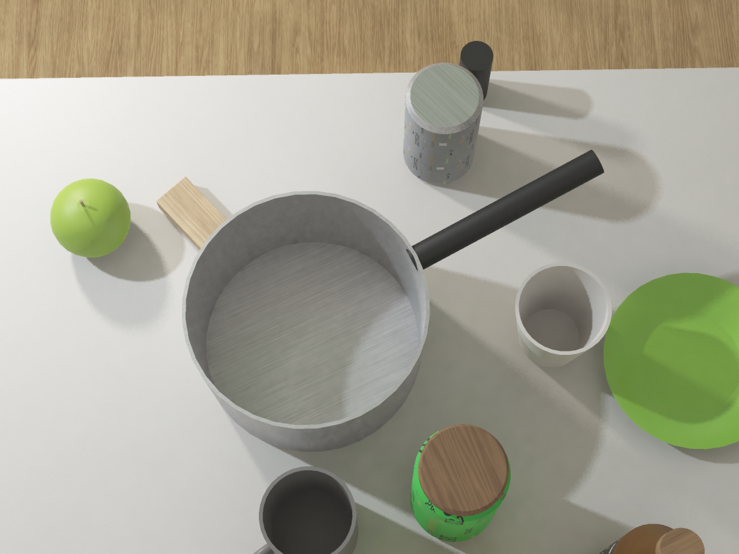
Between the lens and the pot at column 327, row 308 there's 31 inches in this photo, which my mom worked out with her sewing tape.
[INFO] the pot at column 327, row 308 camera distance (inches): 31
